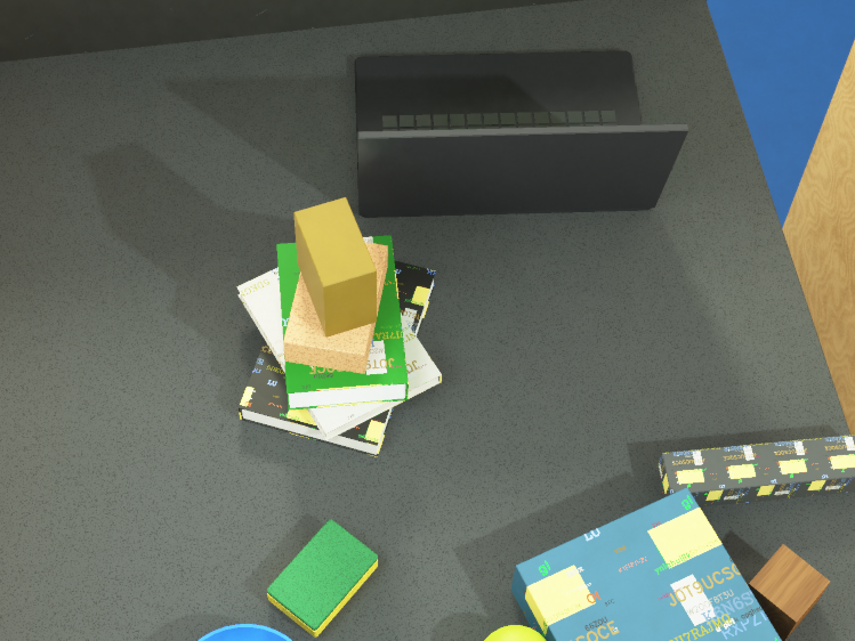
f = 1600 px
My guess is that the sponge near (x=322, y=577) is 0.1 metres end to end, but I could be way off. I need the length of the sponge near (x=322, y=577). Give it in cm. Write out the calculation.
Depth ≈ 149.4 cm
Opposite edges: (289, 616), (356, 538)
Size in the image = √((356 - 289)² + (616 - 538)²) = 103 px
Real size = depth · size in the image / focal length = 149.4 · 103 / 1600 = 9.6 cm
